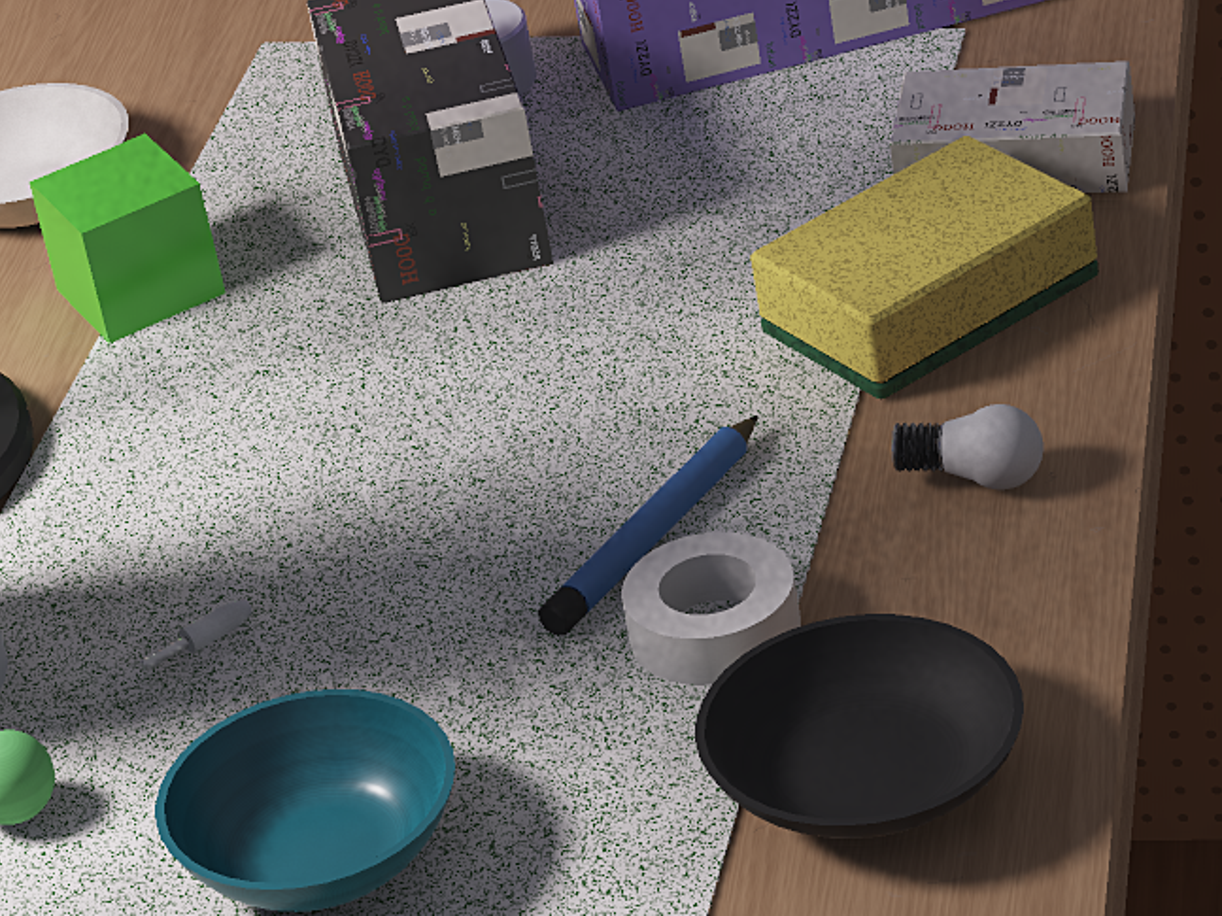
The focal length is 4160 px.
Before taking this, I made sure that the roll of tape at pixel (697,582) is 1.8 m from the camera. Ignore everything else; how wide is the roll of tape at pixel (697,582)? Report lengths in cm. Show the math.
Depth = 180.0 cm (from the question)
Endpoints: (628, 623), (795, 592)
Span in pixels = √((795 − 628)² + (623 − 592)²) = 170 px
Actual span = depth × span in pixels / focal length = 180.0 × 170 / 4160 = 7.4 cm
